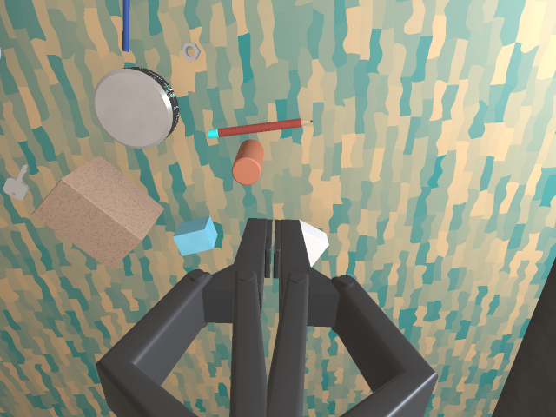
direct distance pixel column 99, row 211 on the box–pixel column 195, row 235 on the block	11.5 cm
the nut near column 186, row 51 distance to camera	34.6 cm
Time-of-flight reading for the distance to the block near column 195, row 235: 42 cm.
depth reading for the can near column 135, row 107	34.8 cm
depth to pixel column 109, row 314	53.1 cm
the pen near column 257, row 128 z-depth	38.3 cm
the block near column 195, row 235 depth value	42 cm
